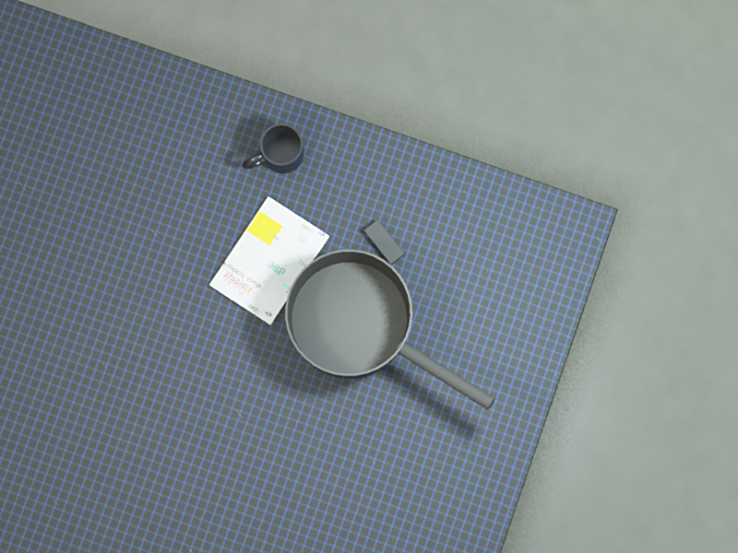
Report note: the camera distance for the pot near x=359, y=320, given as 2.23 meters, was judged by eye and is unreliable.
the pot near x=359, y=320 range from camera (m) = 3.05
